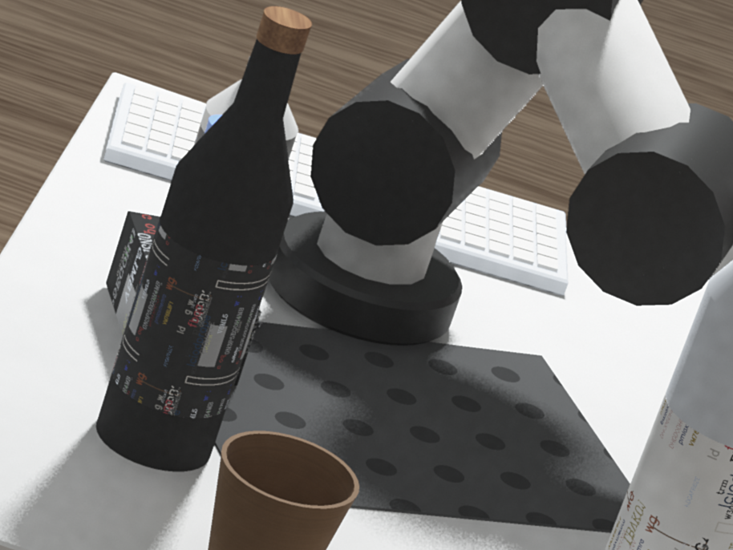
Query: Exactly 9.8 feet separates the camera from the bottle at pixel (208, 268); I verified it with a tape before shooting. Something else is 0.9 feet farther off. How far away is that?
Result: 10.7 feet
